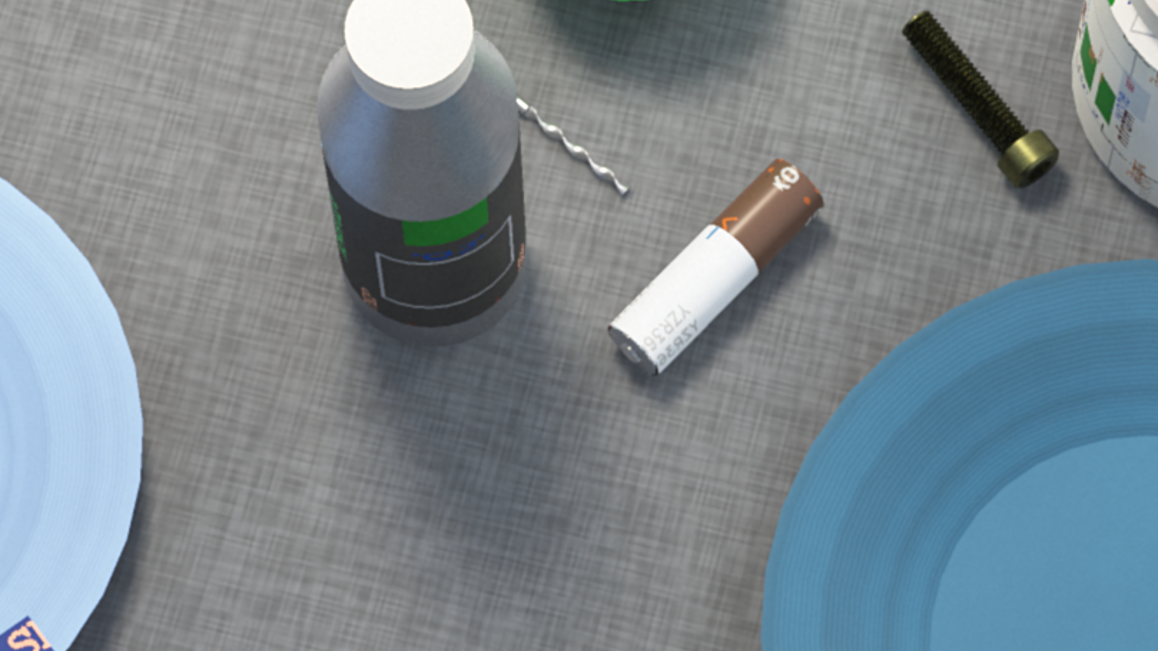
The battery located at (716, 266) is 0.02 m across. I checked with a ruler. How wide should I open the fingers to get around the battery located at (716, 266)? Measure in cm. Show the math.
True size = 2.0 cm (from the question)
So the width is 2.0 cm.
